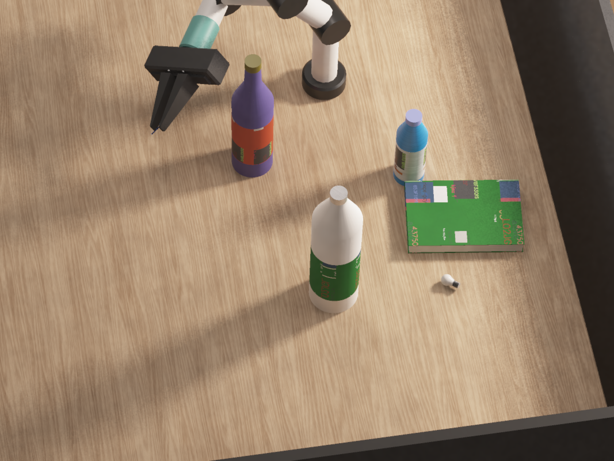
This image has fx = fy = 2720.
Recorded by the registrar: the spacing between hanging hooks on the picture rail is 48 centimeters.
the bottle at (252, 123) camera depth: 485 centimeters
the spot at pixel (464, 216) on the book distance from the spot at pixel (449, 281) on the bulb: 14 centimeters
